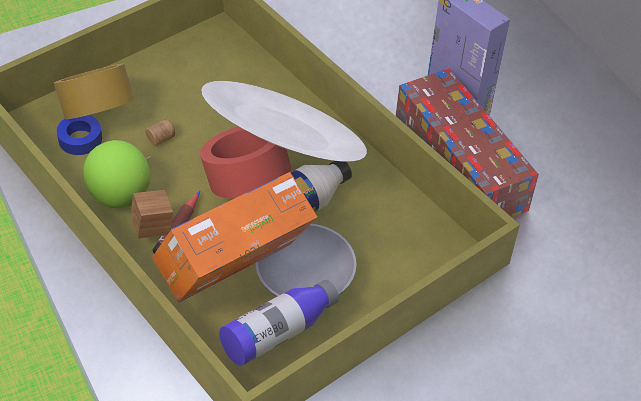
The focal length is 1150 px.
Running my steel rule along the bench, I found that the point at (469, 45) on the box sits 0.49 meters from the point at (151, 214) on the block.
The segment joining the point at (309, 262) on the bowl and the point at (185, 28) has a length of 0.49 meters.
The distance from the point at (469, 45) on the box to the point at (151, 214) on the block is 0.49 meters.
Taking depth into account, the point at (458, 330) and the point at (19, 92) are 0.7 meters apart.
